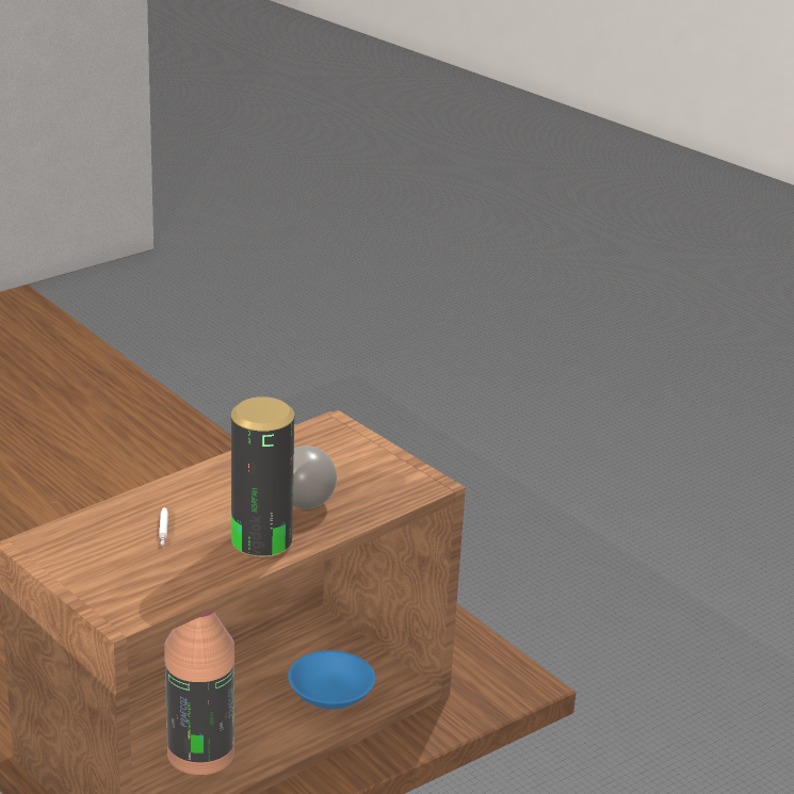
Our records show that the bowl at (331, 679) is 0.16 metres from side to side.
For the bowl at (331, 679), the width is 0.16 metres.
